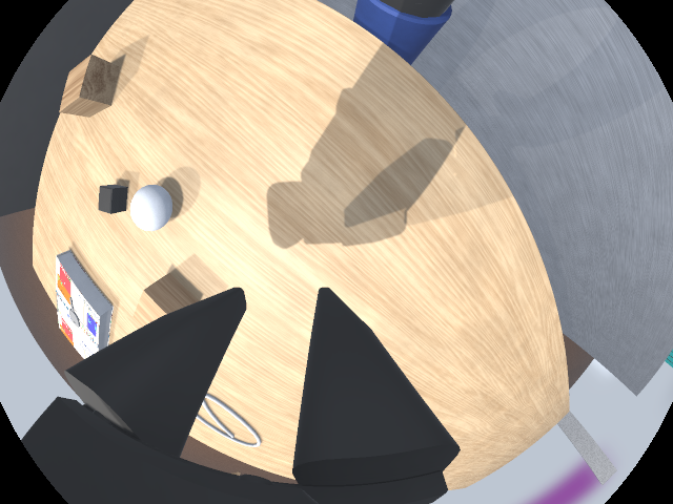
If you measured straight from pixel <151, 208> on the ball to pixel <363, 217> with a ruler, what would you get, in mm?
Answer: Straight line: 170mm.
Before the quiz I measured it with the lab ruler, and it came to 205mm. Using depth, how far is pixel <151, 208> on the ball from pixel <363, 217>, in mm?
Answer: It comes to 205mm.
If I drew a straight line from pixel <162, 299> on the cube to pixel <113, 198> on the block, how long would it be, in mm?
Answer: Straight line: 134mm.
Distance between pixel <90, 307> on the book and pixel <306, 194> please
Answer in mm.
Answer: Straight line: 366mm.
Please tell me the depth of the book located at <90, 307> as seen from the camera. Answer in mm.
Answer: Depth: 192mm.
